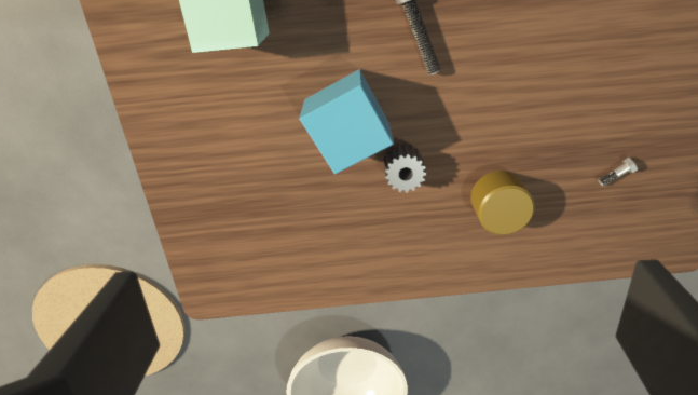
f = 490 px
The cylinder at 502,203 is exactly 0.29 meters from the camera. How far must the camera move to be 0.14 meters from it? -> That comes to 0.15 meters.
